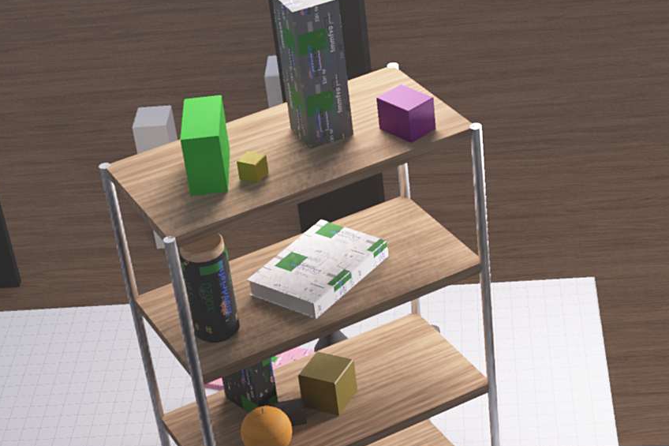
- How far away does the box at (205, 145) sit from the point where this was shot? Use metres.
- 2.1 m
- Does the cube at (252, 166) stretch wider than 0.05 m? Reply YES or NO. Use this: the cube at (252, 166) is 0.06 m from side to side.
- YES
